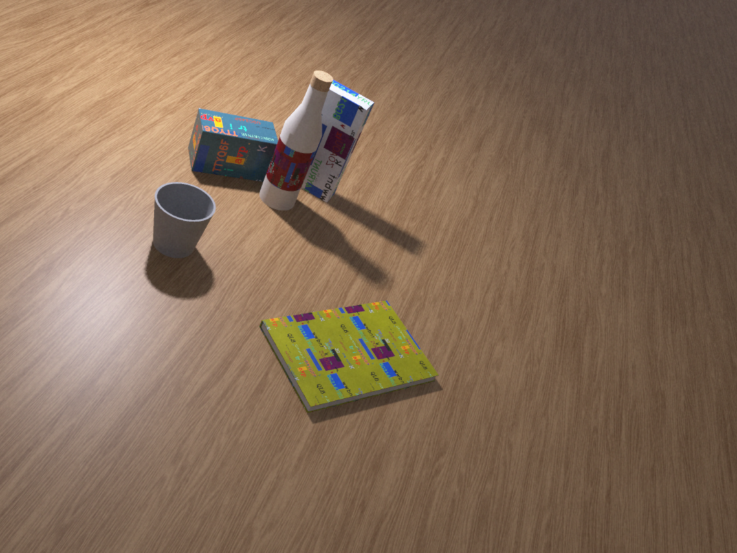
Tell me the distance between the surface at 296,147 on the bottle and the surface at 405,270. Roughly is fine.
0.27m
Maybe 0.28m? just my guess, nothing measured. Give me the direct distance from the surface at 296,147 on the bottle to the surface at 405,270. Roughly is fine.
0.27m
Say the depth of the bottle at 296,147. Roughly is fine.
1.13m
